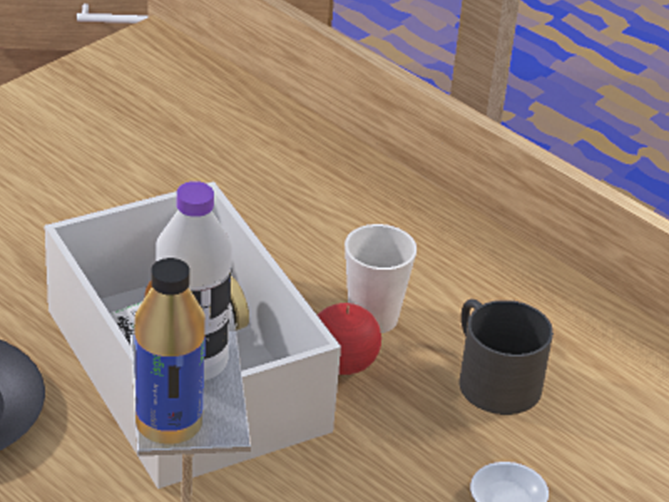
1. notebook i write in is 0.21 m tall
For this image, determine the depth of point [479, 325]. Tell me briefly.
That's 2.01 m.
